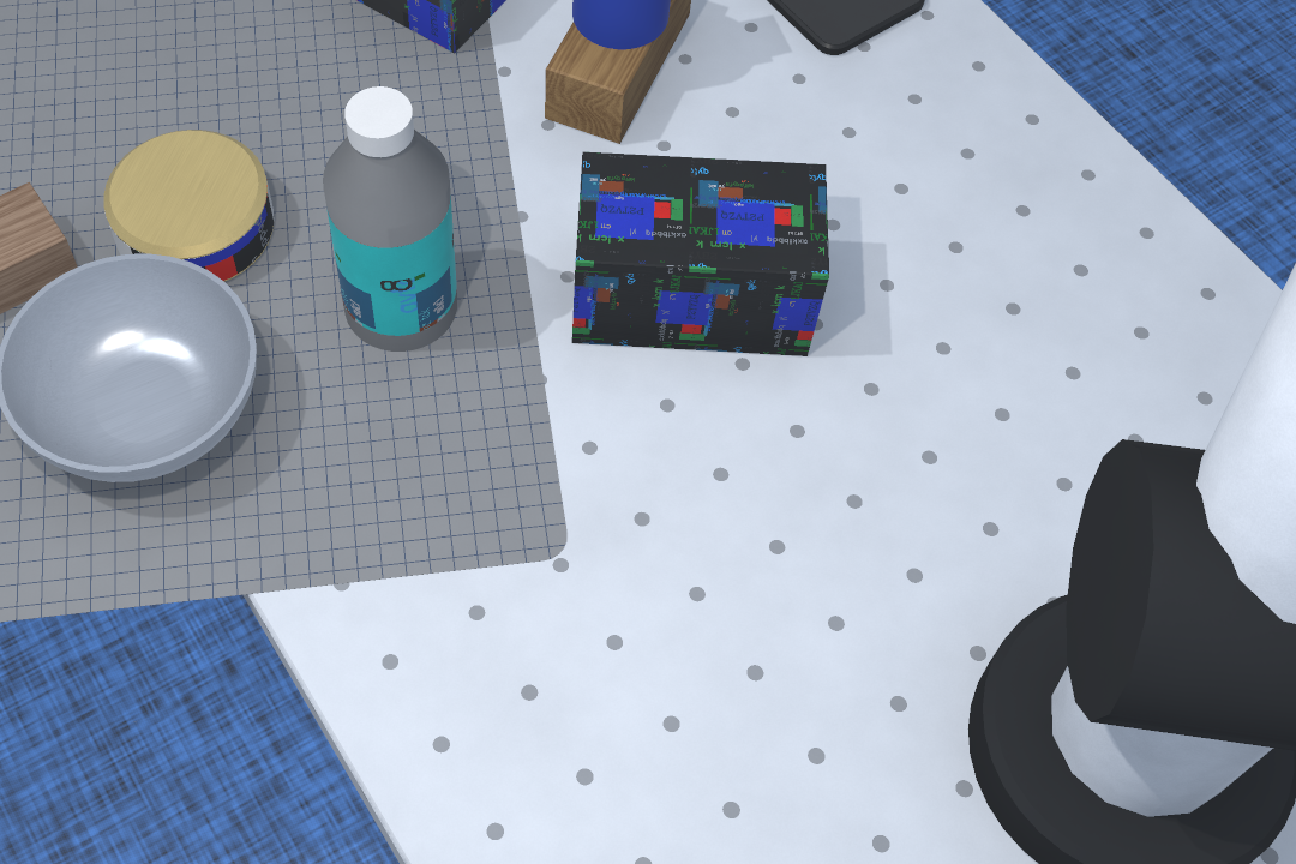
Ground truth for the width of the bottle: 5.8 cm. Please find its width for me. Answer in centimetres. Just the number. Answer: 5.8
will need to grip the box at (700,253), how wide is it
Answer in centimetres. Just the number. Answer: 12.1
